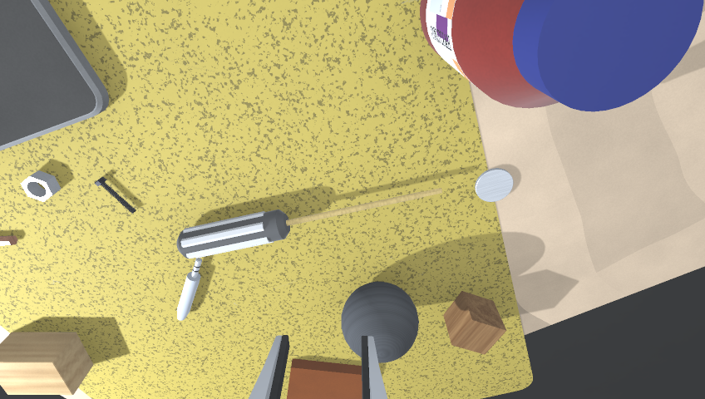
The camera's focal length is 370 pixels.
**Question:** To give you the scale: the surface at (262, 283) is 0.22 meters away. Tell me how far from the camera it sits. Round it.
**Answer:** 0.22 meters

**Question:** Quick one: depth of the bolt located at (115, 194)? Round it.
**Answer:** 0.19 meters

